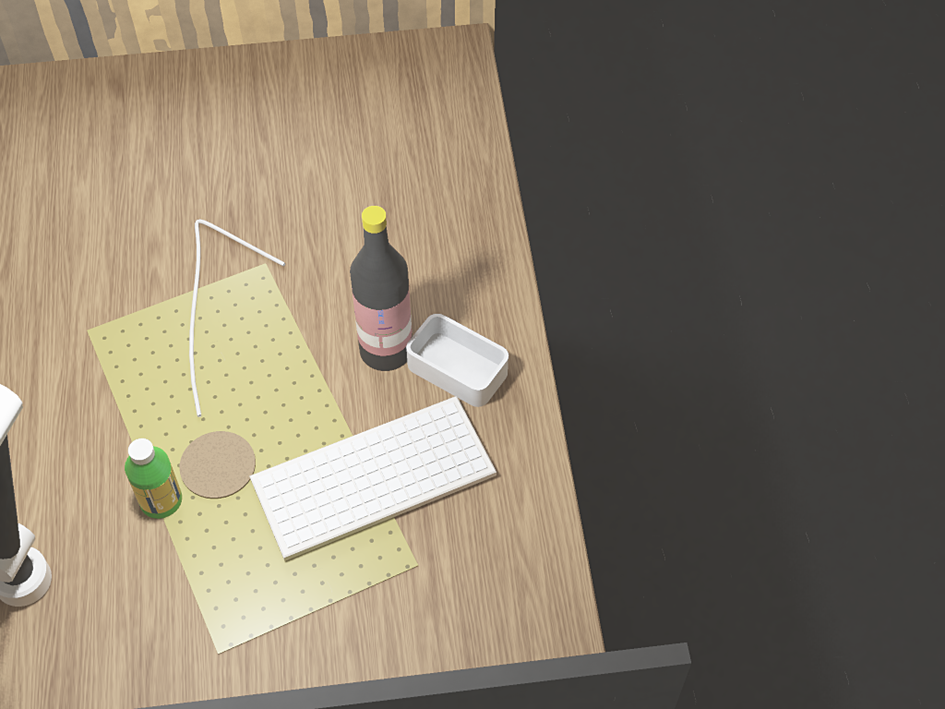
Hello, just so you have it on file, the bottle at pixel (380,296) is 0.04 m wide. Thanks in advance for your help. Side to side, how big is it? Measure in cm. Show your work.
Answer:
Real span = 4.0 cm, as given
There's nothing to calculate: the width is 4.0 cm.
